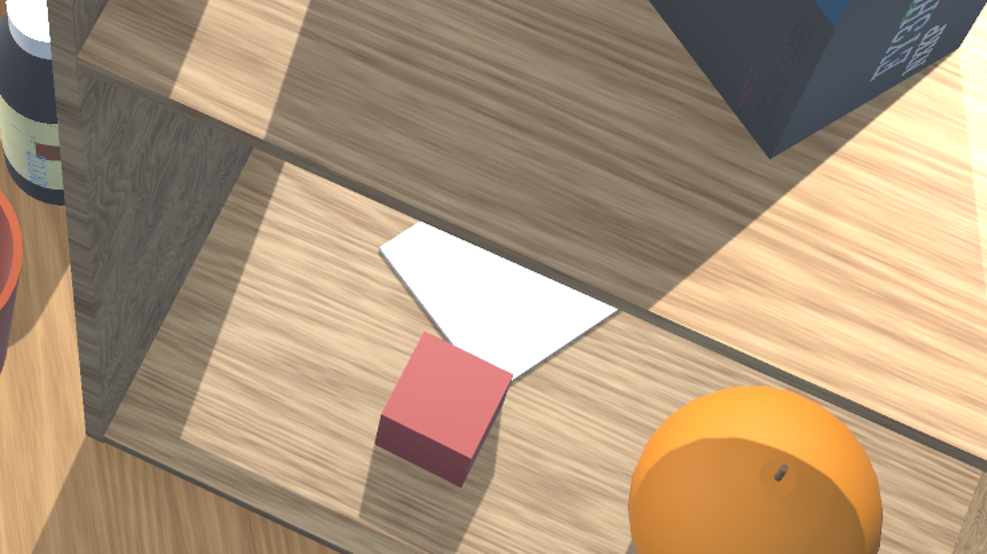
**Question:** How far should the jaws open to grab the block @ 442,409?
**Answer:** around 0.035 metres

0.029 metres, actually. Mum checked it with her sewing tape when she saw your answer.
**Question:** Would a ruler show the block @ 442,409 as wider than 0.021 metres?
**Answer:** yes

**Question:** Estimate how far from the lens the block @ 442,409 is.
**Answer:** around 0.764 metres

